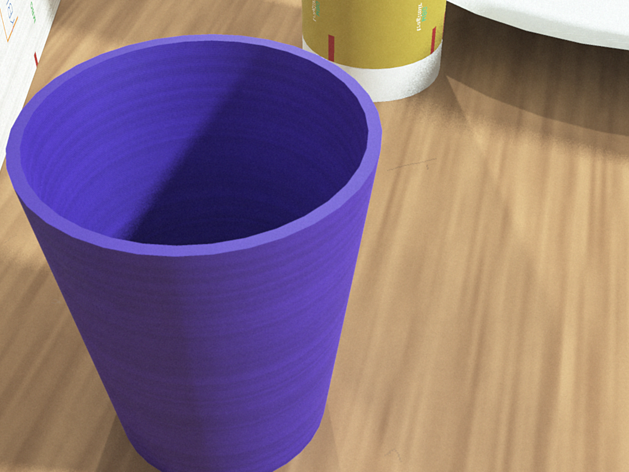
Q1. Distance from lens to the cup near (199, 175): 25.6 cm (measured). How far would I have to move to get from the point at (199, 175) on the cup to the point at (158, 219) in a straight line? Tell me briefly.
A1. 1.6 cm

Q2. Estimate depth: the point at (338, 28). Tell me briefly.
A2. The camera is 35.6 cm from the point at (338, 28).

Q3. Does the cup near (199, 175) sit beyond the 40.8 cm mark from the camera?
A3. No.

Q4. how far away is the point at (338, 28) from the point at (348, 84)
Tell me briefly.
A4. 14.1 cm

